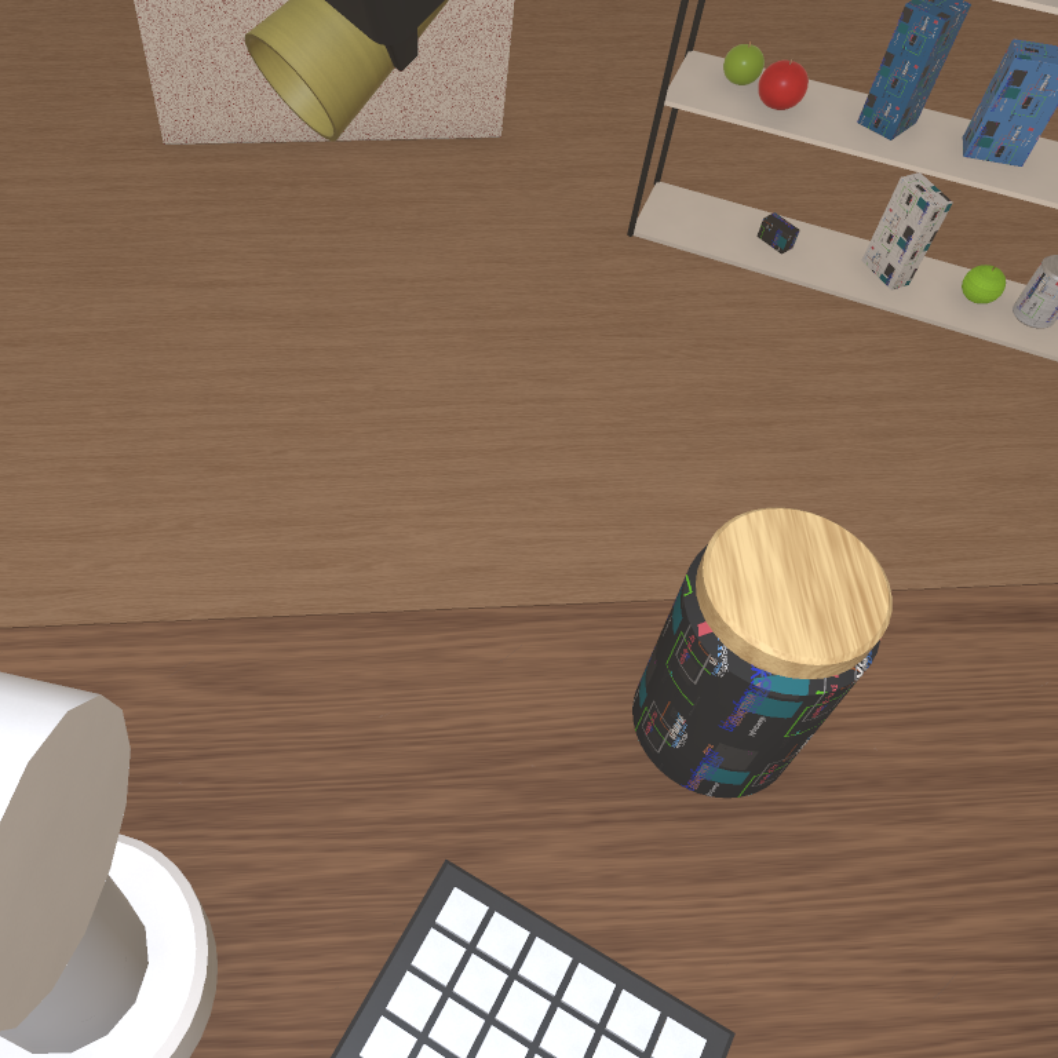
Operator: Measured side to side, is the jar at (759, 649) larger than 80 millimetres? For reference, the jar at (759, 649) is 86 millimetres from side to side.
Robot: Yes
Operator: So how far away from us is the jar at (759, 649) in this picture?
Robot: 435 millimetres
